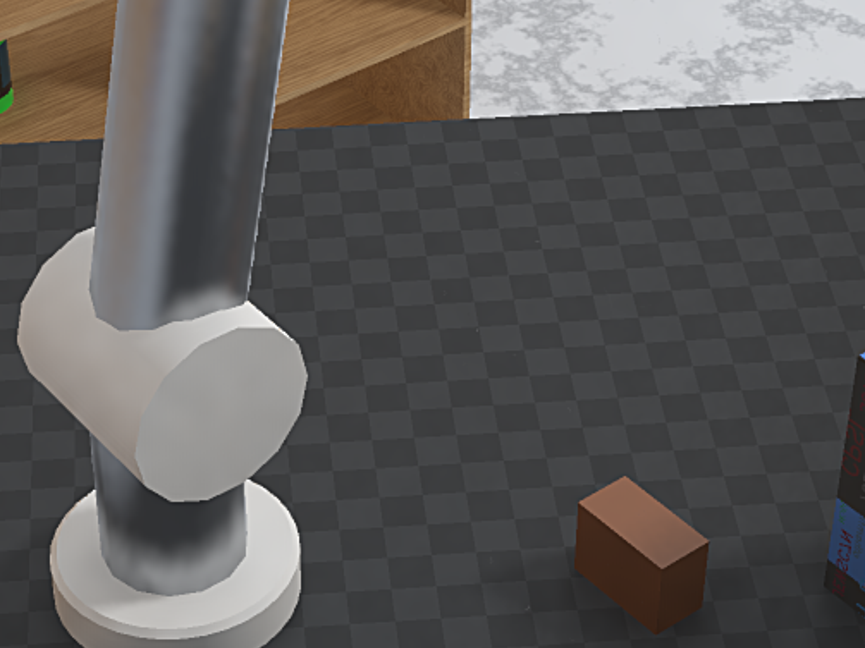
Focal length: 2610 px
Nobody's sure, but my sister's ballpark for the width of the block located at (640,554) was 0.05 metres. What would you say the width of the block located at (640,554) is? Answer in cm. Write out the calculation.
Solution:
Depth ≈ 147.5 cm
Edges: (607, 593), (673, 514)
Size in the image = √((673 - 607)² + (593 - 514)²) = 103 px
True size = depth · size in the image / focal length = 147.5 · 103 / 2610 = 5.8 cm
